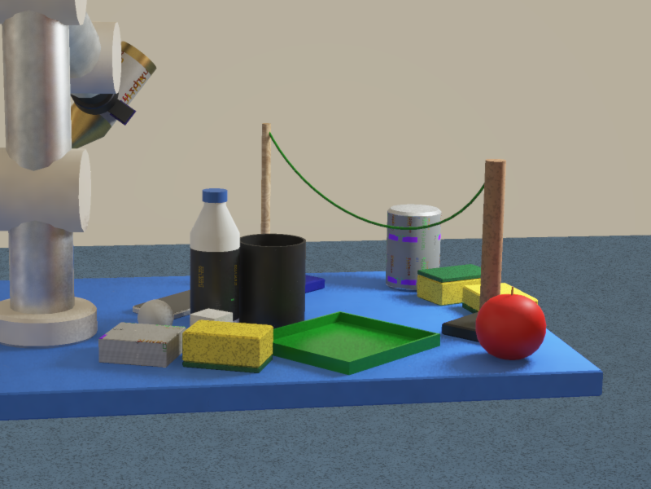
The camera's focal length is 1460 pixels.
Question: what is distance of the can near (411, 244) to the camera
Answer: 1.97 metres

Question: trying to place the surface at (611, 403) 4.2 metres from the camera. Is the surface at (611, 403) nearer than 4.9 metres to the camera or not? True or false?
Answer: True

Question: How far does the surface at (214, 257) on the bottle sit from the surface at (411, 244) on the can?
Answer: 0.35 metres

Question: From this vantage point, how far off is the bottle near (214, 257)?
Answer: 1.73 metres

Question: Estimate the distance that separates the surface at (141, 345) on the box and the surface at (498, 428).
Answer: 2.46 metres

